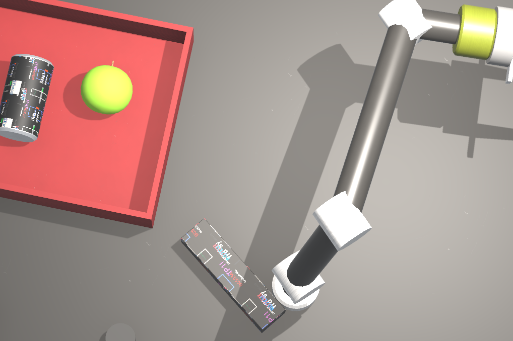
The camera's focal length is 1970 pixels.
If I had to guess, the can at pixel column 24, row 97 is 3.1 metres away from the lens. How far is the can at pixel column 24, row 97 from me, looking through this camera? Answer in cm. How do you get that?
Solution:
Physical span: about 12.9 cm
Endpoints: (14, 139), (34, 56)
Span in the image = sqrt((34 - 14)^2 + (139 - 56)^2) = 85 px
Depth = focal length * physical span / span in the image = 1970 * 12.9 / 85 = 299.0 cm
